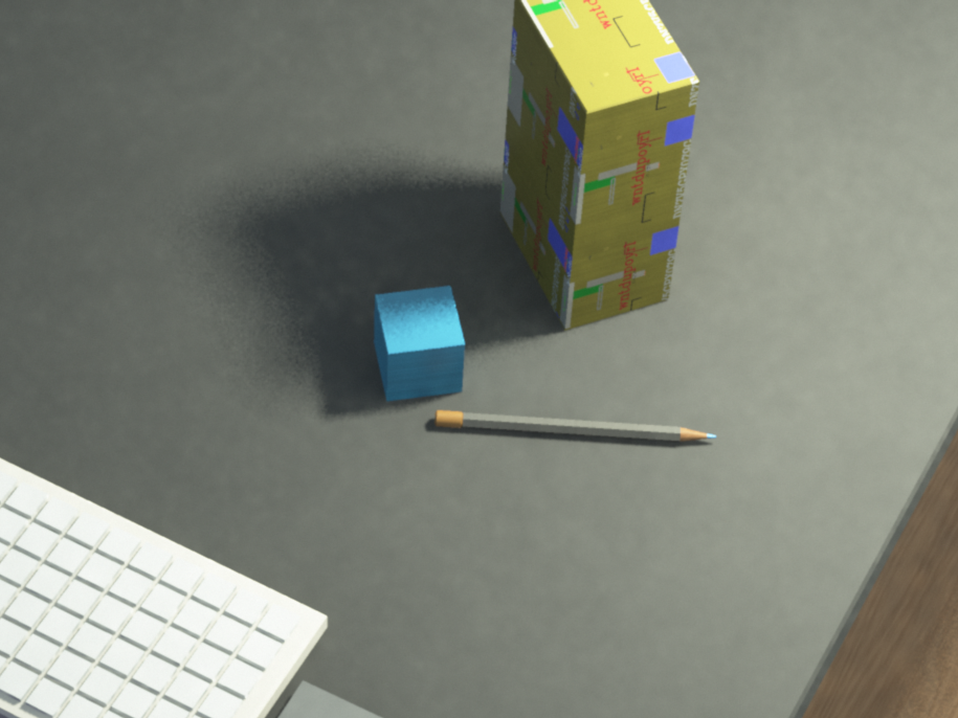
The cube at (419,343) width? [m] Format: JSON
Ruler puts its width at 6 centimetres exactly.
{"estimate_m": 0.06}
